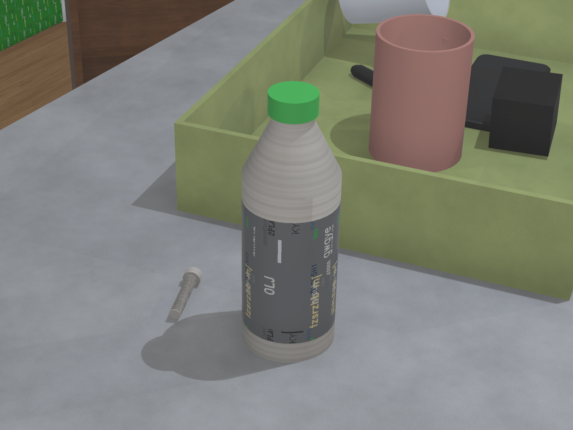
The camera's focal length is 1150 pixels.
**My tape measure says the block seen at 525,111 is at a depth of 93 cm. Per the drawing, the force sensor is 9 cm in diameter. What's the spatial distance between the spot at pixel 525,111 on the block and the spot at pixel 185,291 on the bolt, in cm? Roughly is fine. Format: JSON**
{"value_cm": 33}

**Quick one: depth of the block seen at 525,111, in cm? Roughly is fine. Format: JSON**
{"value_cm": 93}

